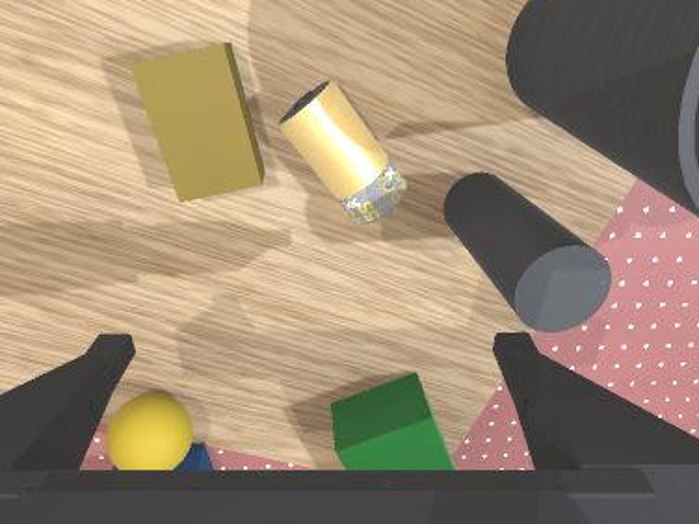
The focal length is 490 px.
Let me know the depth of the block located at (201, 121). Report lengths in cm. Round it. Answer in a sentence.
Relative to the camera, the block located at (201, 121) sits at a depth of 17 centimeters.
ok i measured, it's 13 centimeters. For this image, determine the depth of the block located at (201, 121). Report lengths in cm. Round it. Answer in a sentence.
Seen from the camera, the block located at (201, 121) lies at a depth of 13 centimeters.
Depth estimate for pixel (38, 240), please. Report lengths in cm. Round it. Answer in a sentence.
The camera sees pixel (38, 240) at a depth of 15 centimeters.
